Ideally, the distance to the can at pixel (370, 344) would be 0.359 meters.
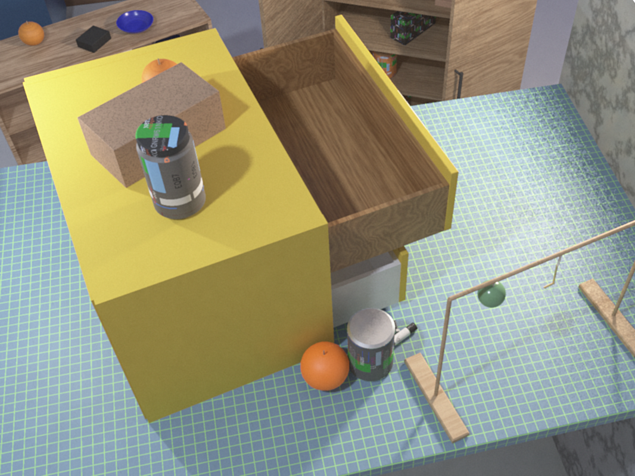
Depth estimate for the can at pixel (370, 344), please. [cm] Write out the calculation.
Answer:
Actual span ≈ 7.0 cm
Edges: (348, 344), (394, 344)
Apparent span = 394 - 348 = 46 px
Focal length ≈ 800 px
Depth = focal length × actual span / apparent span = 800 × 7.0 / 46 = 121.7 cm
